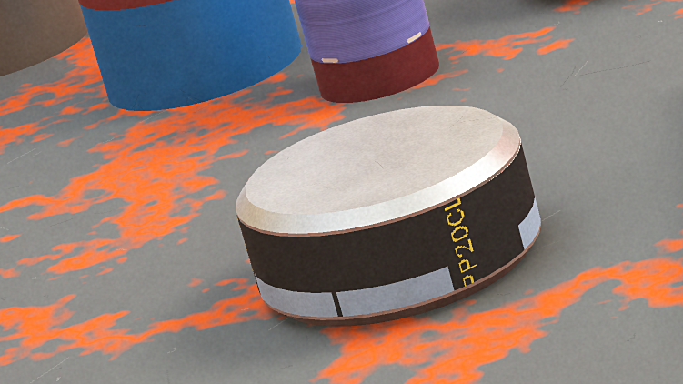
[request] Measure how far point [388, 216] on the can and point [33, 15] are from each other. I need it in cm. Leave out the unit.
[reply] 38.6
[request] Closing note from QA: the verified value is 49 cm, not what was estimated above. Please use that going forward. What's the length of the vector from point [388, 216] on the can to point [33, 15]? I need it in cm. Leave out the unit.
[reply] 49
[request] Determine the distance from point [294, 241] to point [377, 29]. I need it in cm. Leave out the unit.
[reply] 25.2
